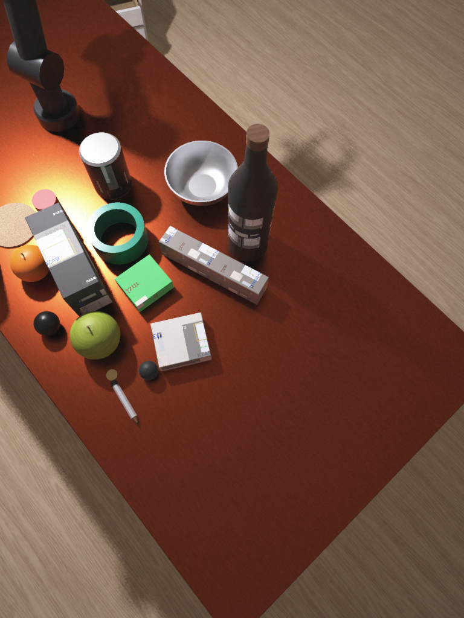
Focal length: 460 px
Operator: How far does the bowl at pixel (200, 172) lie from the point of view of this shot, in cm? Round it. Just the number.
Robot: 93
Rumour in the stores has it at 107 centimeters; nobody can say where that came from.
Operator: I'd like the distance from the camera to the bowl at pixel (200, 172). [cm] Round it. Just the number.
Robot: 93
